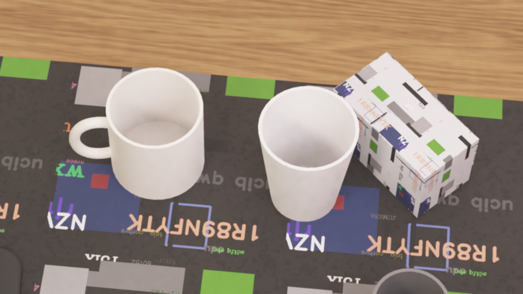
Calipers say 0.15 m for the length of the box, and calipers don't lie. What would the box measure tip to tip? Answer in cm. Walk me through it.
Real size = 15.0 cm (given)
No estimate is needed, so the answer is 15.0 cm.
